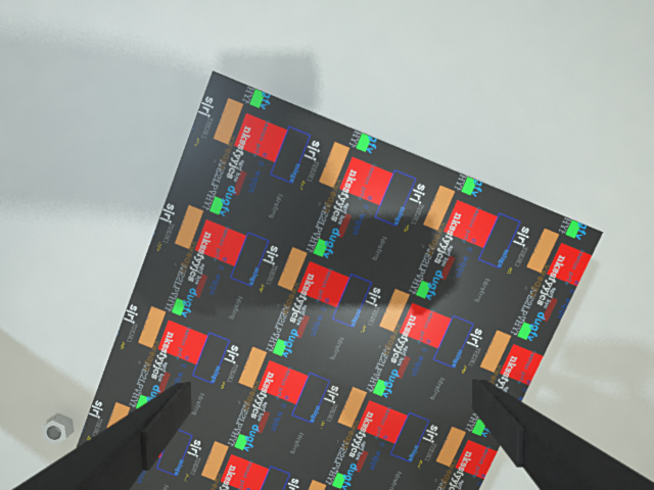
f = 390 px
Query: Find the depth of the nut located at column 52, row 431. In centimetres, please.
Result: 33.4 cm.
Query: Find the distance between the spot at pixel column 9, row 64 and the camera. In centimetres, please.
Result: 31 cm.
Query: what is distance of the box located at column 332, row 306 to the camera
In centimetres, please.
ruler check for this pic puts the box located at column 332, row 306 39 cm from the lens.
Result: 39 cm.
